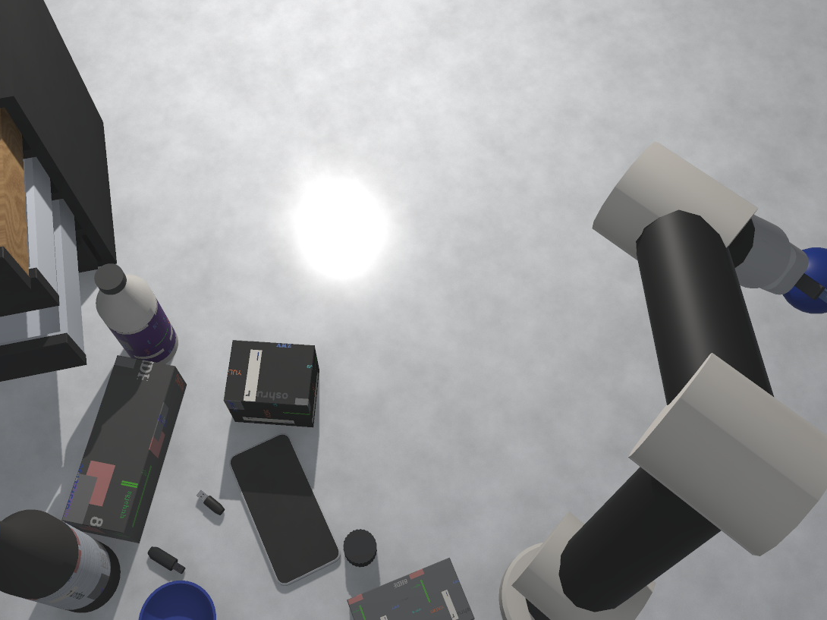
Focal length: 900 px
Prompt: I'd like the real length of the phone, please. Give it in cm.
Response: 15.7

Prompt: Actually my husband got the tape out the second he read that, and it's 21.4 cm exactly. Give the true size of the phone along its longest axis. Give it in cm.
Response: 21.4

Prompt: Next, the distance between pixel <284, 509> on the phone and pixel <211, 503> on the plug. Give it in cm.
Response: 11.3

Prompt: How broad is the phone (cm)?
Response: 10.4

